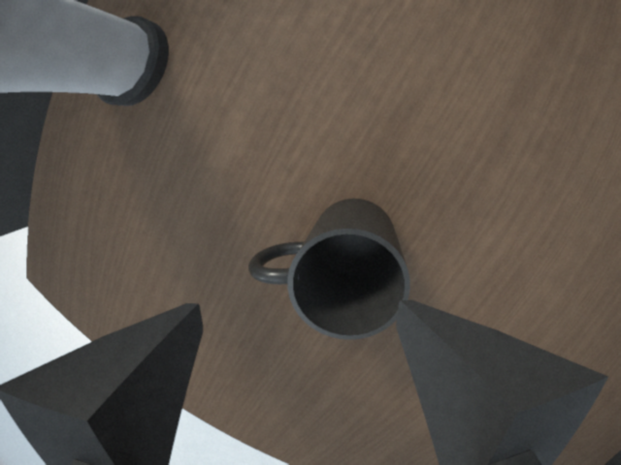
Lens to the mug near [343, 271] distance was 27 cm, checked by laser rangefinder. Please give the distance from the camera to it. 27 cm
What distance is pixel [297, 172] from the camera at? approx. 25.8 cm
